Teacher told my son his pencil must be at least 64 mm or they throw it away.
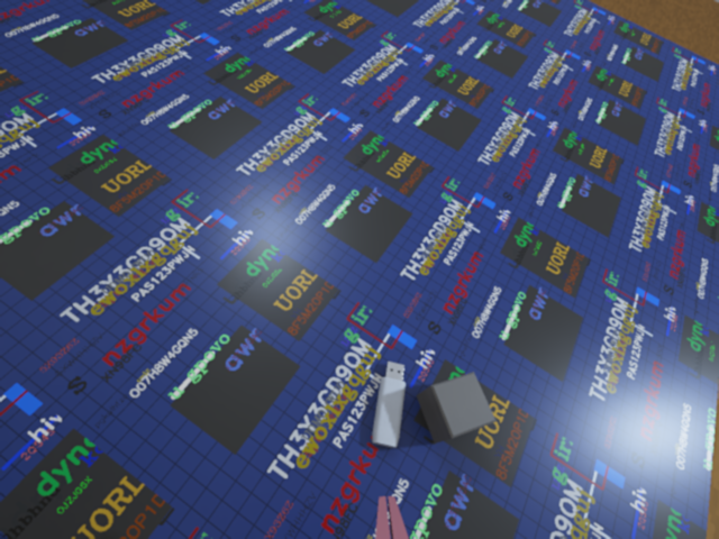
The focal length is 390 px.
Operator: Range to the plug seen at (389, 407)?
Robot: about 259 mm
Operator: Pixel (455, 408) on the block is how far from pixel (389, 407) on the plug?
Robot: about 43 mm
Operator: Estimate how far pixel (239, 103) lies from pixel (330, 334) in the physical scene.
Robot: about 251 mm
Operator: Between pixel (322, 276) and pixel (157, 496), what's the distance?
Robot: about 172 mm
